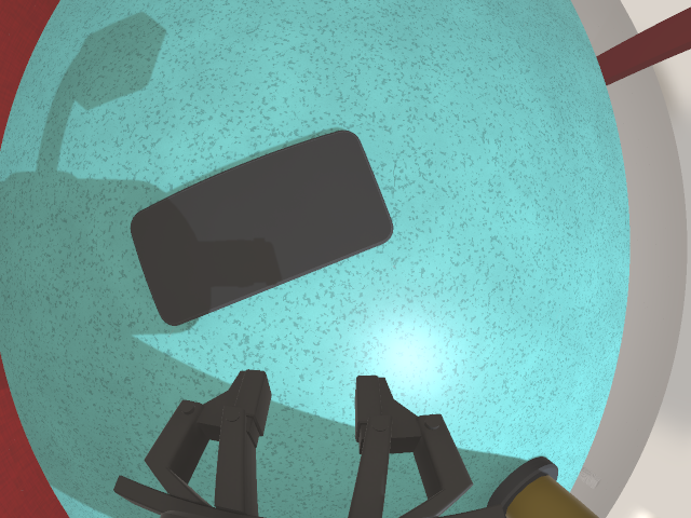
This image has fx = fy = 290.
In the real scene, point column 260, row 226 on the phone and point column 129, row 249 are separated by 9.1 cm, point to point.
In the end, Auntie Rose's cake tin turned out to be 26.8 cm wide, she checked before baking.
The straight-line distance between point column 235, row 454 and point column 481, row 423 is 21 cm.
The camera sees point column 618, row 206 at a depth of 22 cm.
